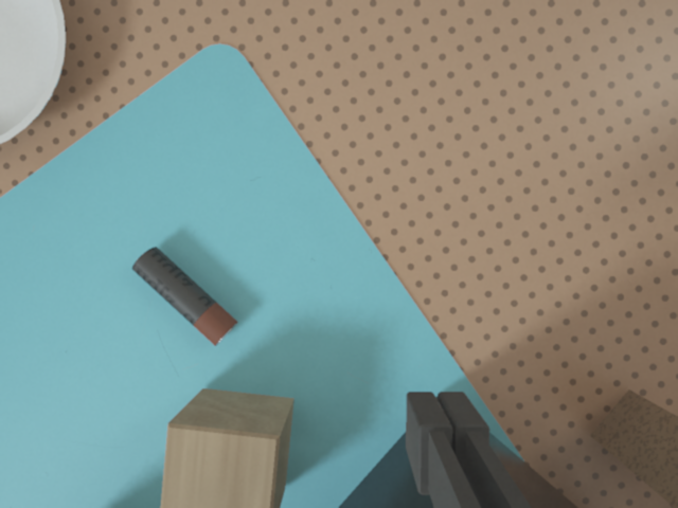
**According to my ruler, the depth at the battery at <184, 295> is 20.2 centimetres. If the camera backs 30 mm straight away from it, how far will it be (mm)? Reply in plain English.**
Going by the figure you gave, it's 232 mm.

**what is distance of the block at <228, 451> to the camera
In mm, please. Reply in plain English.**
175 mm from the camera.

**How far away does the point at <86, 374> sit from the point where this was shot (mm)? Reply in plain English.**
The depth is 219 mm.

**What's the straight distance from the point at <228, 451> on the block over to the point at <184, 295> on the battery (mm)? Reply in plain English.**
Straight line: 67 mm.

